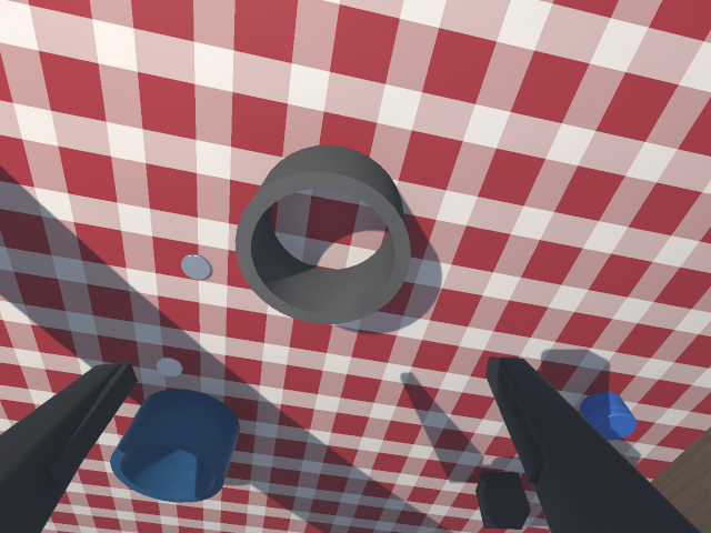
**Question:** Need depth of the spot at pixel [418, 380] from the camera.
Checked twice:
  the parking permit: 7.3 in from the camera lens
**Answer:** 12.7 in

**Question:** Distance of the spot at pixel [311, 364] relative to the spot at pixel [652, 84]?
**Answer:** 11.1 in

